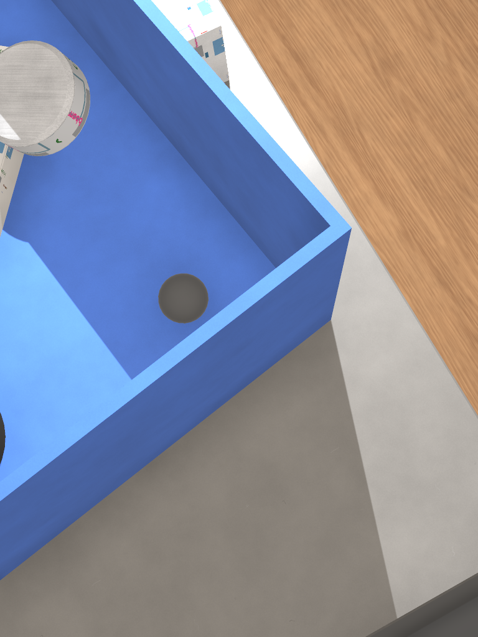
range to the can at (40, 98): 58.6 centimeters
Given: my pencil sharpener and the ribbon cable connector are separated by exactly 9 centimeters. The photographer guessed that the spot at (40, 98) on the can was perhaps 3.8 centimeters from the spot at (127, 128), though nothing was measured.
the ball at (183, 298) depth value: 58.4 centimeters
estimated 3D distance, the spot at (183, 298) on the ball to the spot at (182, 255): 6.1 centimeters
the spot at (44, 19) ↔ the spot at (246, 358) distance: 39.5 centimeters
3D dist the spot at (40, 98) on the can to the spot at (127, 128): 9.4 centimeters
